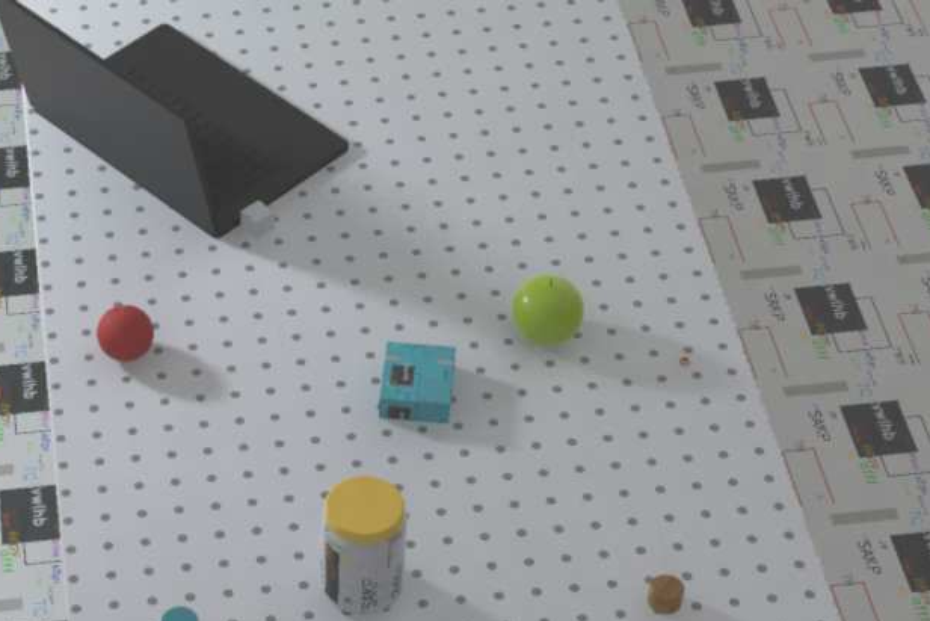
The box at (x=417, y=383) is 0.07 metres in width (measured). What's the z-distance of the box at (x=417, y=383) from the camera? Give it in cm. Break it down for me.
Actual size = 7.0 cm (as stated)
Endpoints: (382, 379), (452, 385)
Size in pixels = sqrt((452 - 382)**2 + (385 - 379)**2) = 70 px
Focal length ~ 2300 px
Depth = focal length * actual size / size in pixels = 2300 * 7.0 / 70 = 230.0 cm
